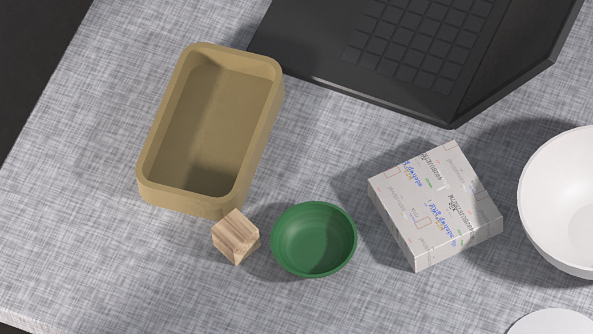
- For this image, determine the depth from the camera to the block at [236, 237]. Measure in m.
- Approx. 2.74 m
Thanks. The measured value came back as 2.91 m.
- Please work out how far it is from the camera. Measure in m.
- 2.91 m
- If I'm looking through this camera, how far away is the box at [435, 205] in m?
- Approx. 2.92 m
